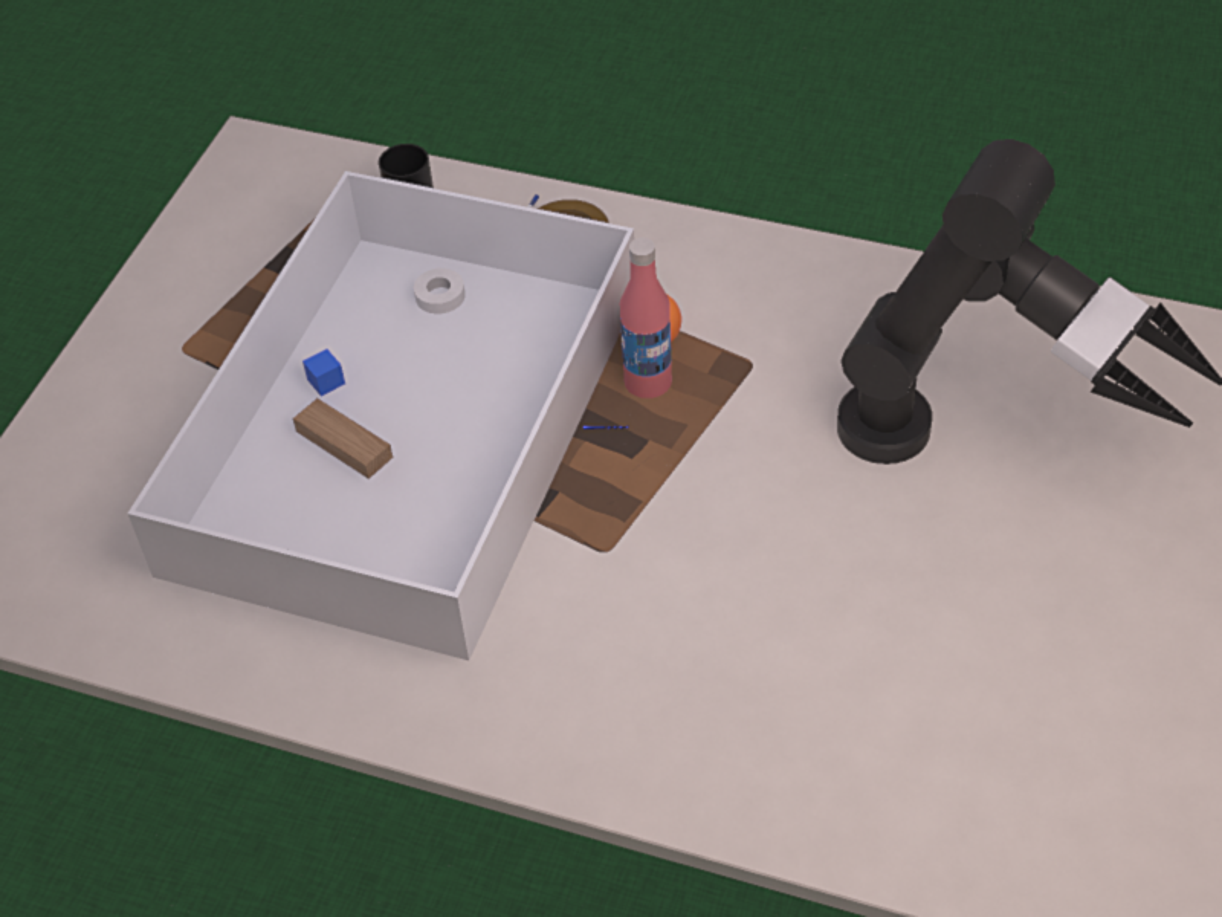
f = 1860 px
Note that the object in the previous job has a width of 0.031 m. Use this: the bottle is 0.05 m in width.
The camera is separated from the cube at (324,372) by 1.99 m.
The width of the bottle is 0.05 m.
